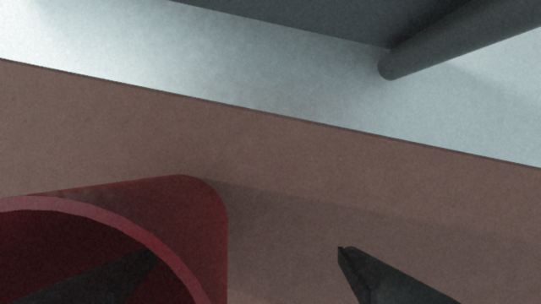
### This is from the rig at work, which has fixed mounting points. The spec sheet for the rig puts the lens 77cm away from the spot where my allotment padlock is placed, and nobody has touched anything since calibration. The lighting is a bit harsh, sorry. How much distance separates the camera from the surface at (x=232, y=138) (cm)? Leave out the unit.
14.8

